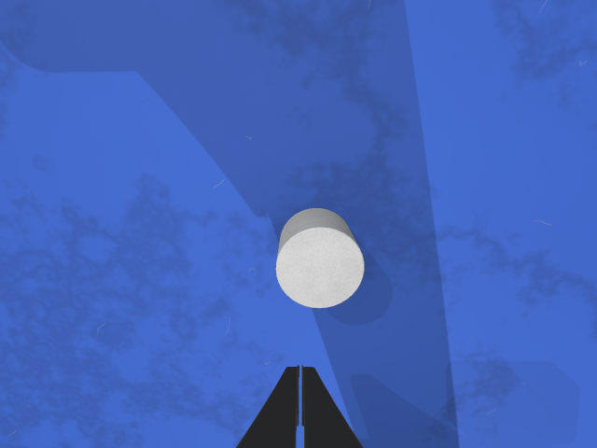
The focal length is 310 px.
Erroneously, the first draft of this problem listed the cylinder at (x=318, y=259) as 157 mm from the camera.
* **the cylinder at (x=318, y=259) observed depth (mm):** 125
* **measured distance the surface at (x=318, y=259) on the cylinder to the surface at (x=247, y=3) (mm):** 108
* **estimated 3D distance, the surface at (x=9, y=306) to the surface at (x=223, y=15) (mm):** 184
